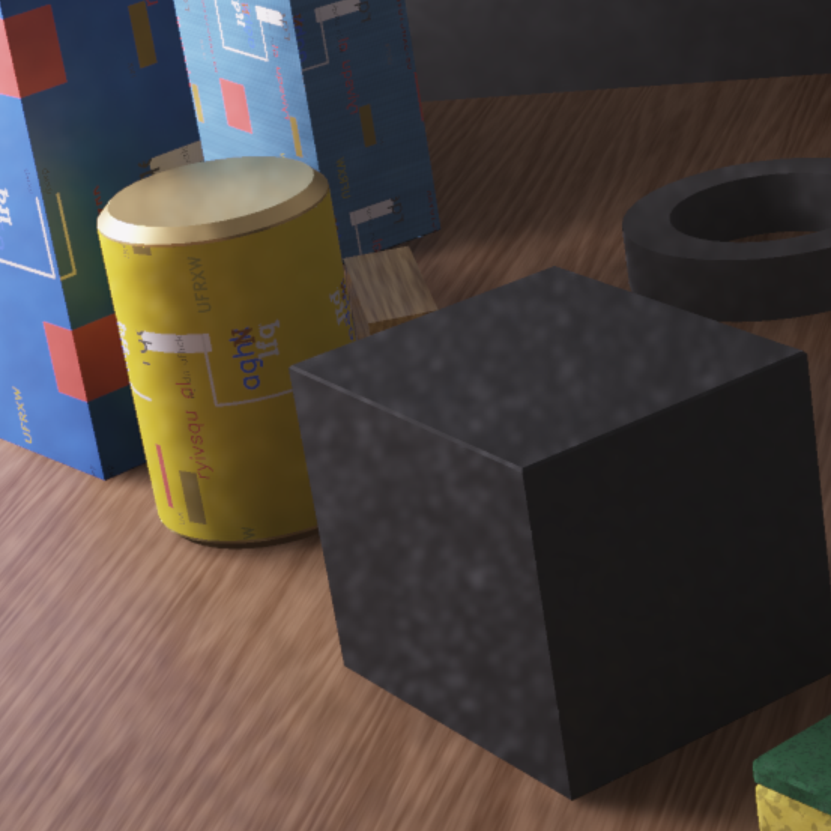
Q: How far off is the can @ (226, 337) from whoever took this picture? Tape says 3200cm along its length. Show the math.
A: 3200cm can't be right, so I'll go by the picture.
Physical size ≈ 12.5 cm
Edge pixels: (204, 163), (280, 543)
Apparent size = sqrt((280 - 204)^2 + (543 - 163)^2) = 388 px
Focal length ≈ 2780 px
Distance from the camera = focal length * physical size / apparent size = 2780 * 12.5 / 388 = 89.6 cm
